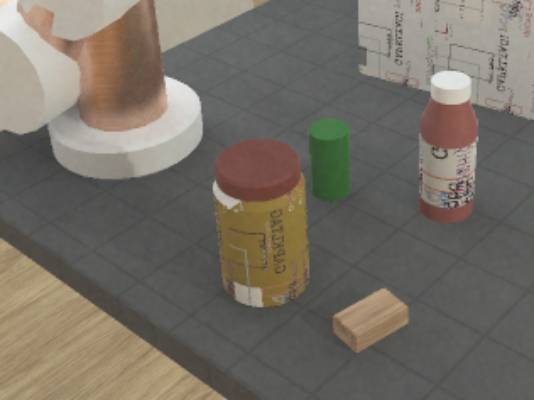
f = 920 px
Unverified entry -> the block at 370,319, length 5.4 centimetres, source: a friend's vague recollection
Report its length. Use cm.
Approx. 4.9 cm
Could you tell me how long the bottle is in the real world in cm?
Approx. 12.5 cm
